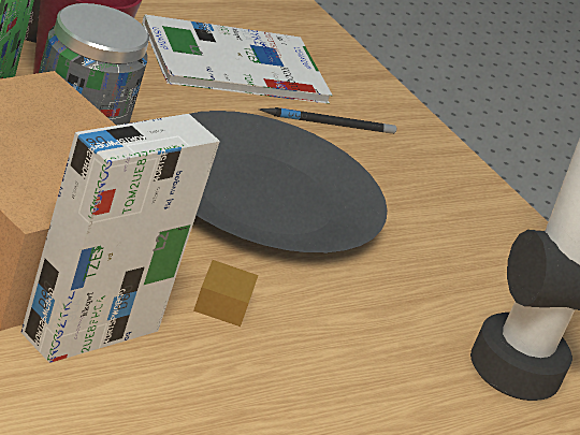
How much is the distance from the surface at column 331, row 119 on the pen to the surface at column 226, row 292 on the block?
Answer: 369 mm
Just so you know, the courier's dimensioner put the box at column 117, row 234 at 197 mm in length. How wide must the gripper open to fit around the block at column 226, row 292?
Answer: 41 mm
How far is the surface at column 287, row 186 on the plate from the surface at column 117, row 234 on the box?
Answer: 382 mm
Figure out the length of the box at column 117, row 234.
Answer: 197 mm
